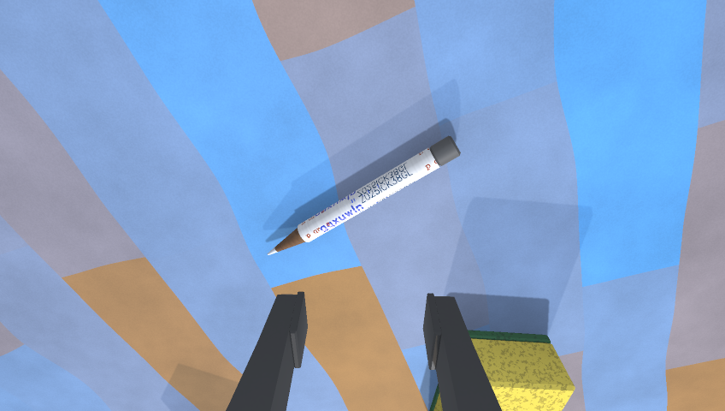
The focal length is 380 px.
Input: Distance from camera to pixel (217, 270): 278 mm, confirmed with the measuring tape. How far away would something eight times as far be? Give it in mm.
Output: 2224 mm
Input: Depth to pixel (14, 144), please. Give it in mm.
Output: 228 mm
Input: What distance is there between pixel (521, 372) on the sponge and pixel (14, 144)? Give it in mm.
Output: 363 mm
